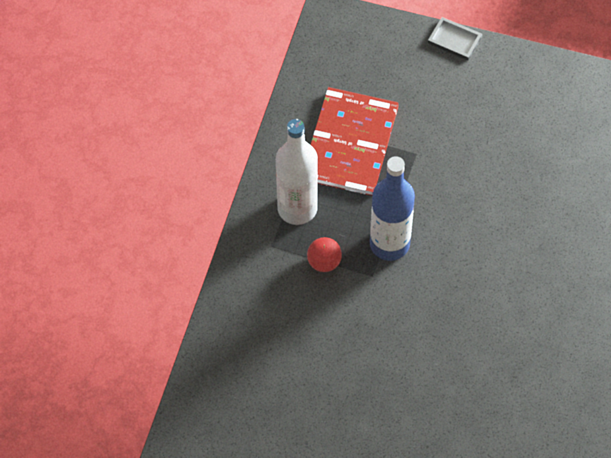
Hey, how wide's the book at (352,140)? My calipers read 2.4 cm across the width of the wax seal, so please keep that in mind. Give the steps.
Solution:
Distance ≈ 345.9 cm
Opposite edges: (315, 131), (385, 150)
Apparent size = √((385 - 315)² + (150 - 131)²) = 73 px
Focal length ≈ 1770 px
Physical size = distance × apparent size / focal length = 345.9 × 73 / 1770 = 14.3 cm
